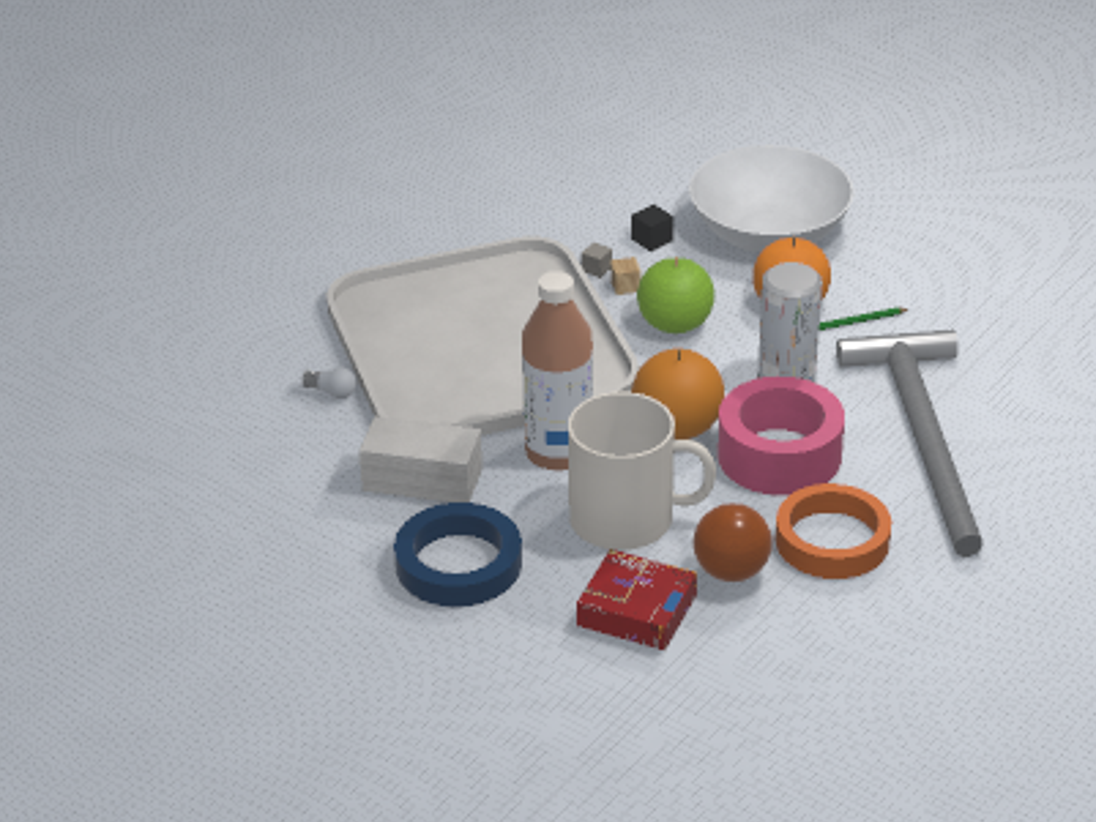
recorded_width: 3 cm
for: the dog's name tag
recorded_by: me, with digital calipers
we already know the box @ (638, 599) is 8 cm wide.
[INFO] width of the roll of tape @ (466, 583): 10 cm
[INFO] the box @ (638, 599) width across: 8 cm
